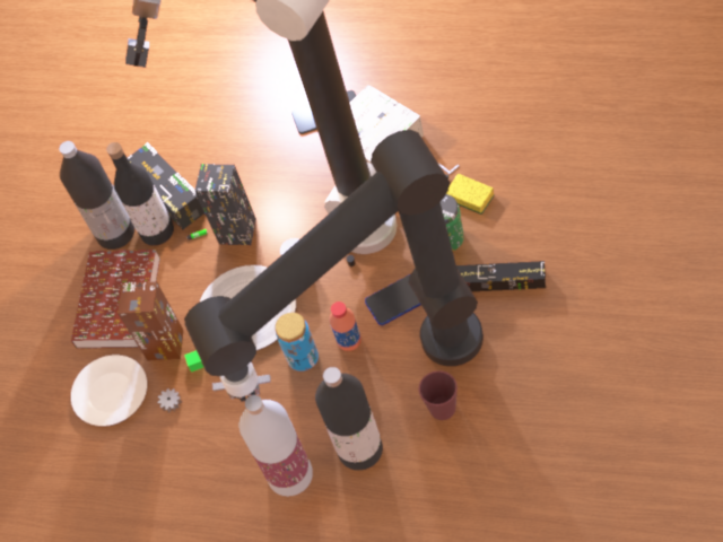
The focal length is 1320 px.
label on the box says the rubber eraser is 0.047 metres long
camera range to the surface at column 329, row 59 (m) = 2.3
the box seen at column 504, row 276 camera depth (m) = 2.6
